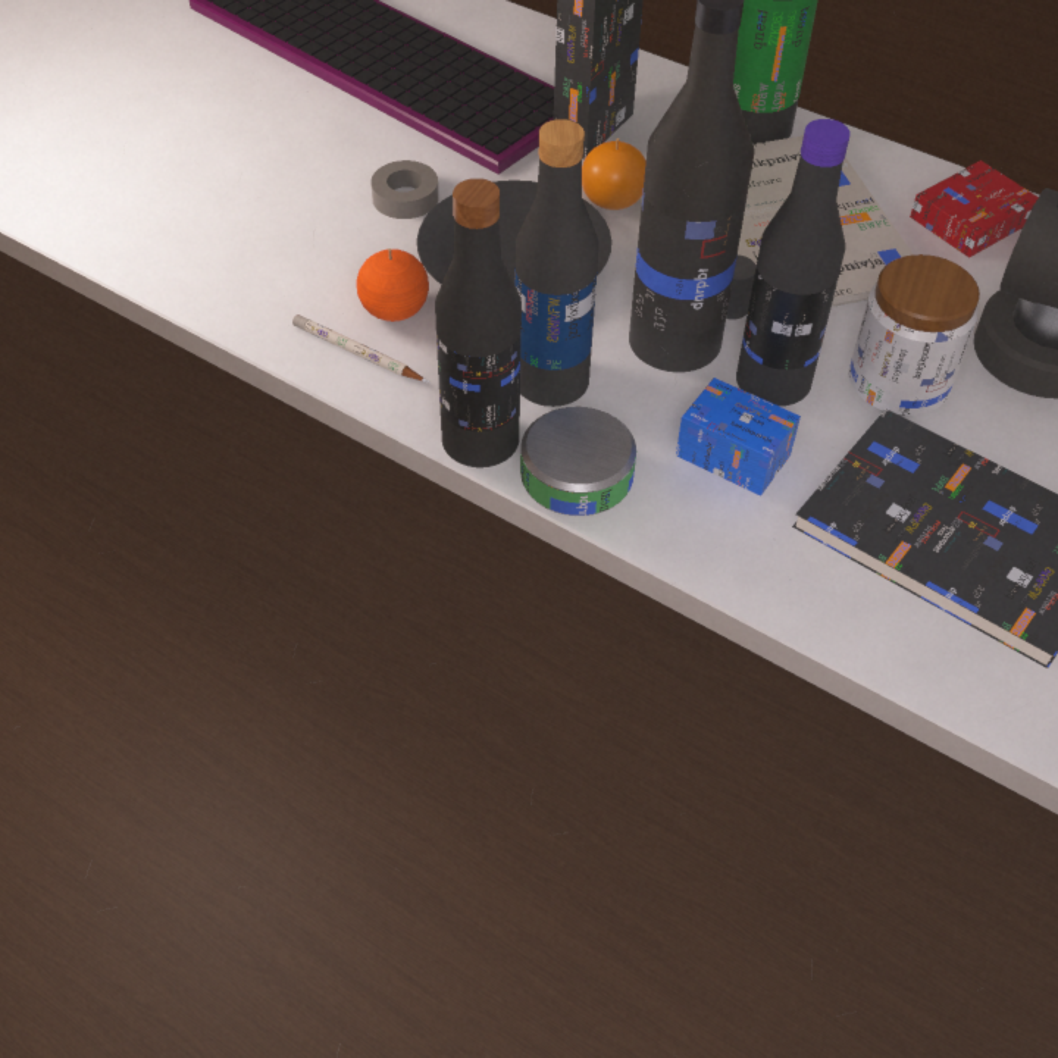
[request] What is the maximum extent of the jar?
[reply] I'd put the jar at 4.6 in.
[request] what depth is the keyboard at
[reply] Roughly 52.7 in from the viewpoint.
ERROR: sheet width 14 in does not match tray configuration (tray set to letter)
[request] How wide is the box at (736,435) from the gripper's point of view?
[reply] Somewhere near 3.2 in.
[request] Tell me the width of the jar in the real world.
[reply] 3.1 in or so.
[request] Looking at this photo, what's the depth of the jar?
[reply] It's about 39.3 in away.
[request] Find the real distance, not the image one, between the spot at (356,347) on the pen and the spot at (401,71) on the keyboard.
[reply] They're about 15.1 in apart.
